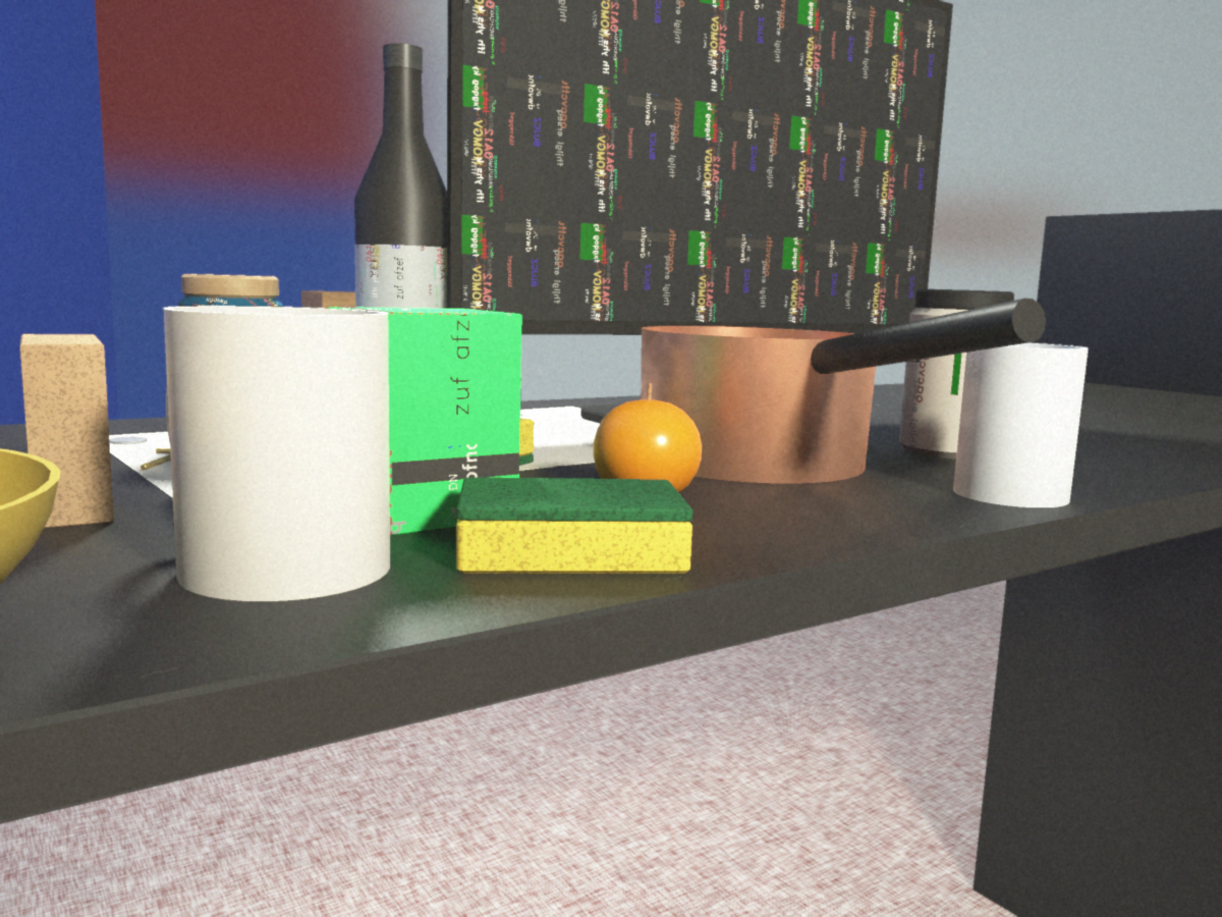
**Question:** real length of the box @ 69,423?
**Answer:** Maybe 9.4cm.

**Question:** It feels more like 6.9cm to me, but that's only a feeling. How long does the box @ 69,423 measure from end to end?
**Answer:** About 9.4cm, I think.

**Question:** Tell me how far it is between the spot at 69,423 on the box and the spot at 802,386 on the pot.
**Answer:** The distance is about 41.9cm.

